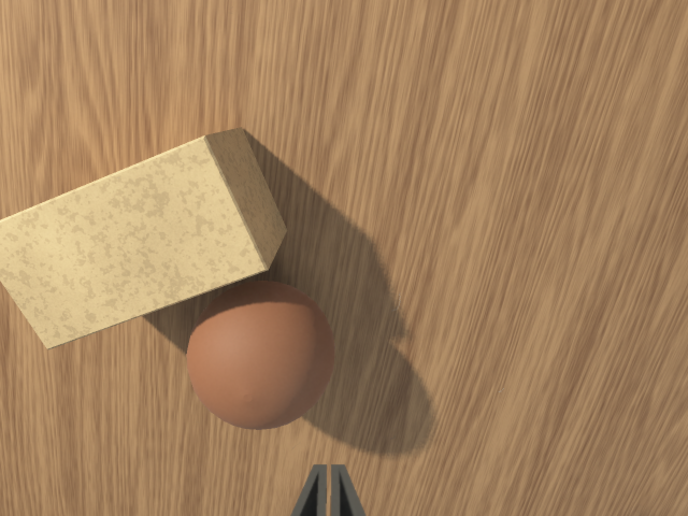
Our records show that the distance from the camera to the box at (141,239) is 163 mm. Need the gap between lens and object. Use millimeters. 163 mm
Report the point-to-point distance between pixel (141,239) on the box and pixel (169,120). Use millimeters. approx. 70 mm
